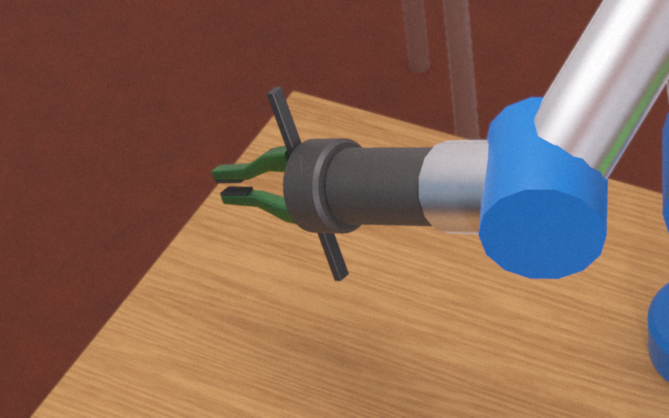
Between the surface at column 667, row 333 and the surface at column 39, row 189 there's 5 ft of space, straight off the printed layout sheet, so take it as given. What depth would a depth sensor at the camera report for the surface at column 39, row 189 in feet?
9 ft
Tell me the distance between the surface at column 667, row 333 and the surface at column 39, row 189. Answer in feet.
5 ft
